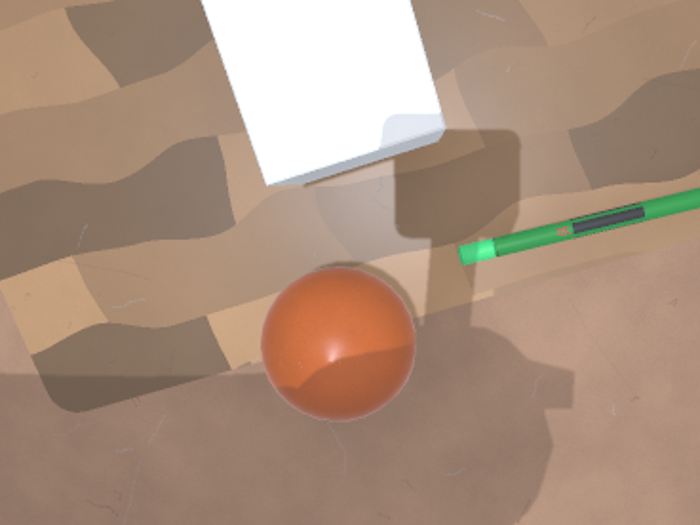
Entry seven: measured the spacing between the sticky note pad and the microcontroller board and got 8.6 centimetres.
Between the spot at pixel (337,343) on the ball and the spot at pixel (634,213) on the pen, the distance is 12.6 centimetres.
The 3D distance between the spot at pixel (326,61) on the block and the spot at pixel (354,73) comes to 0.9 centimetres.
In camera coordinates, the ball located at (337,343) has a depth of 20.2 centimetres.
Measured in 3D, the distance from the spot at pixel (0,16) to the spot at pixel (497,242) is 20.2 centimetres.
